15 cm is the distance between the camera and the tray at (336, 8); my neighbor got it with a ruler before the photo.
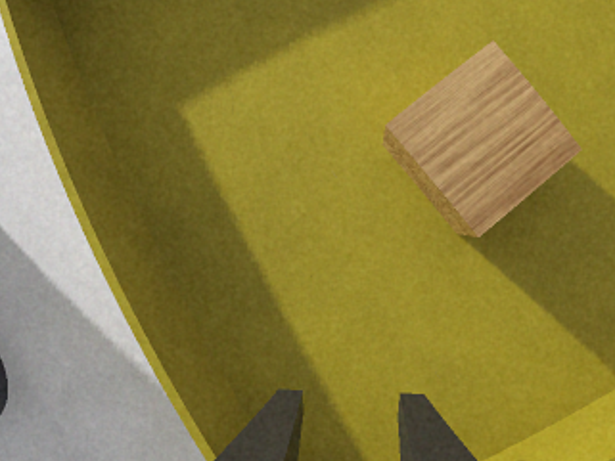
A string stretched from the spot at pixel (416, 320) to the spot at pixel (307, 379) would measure 4 cm.
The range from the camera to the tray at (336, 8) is 15 cm.
